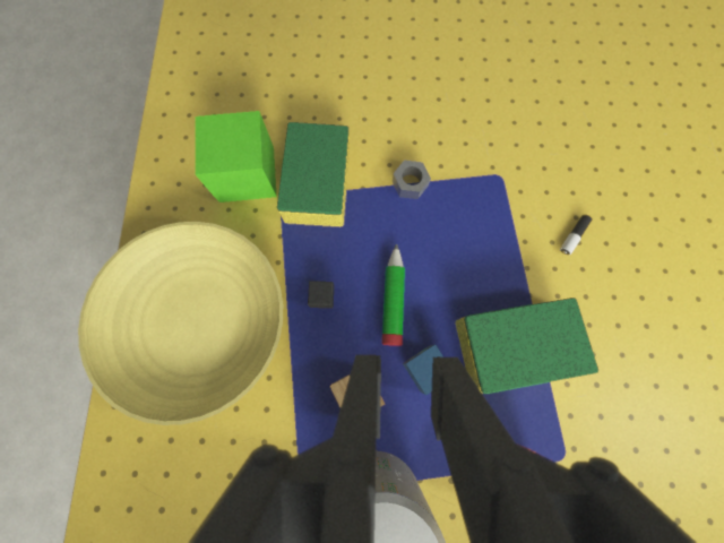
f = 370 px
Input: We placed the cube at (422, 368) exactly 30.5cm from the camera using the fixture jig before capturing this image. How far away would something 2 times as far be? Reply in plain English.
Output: It works out to 61cm.
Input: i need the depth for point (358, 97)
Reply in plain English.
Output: Measured from the camera, point (358, 97) is 40.2cm away.
